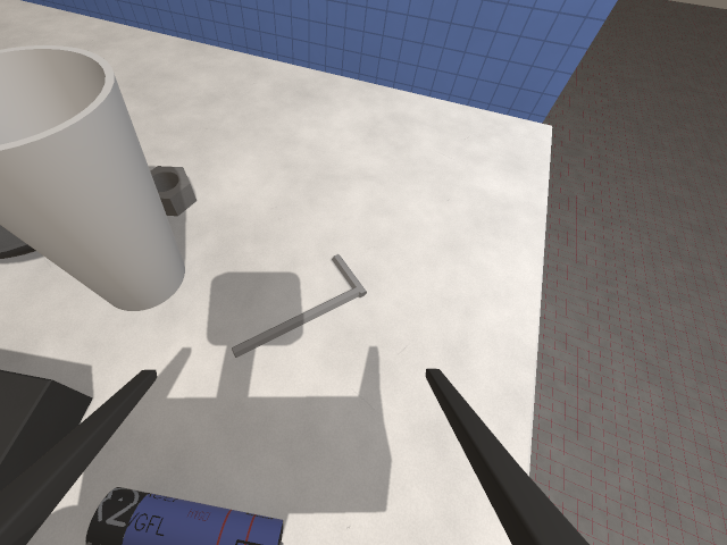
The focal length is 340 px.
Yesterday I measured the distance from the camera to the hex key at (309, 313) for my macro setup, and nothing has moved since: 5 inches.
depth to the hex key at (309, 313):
5 inches
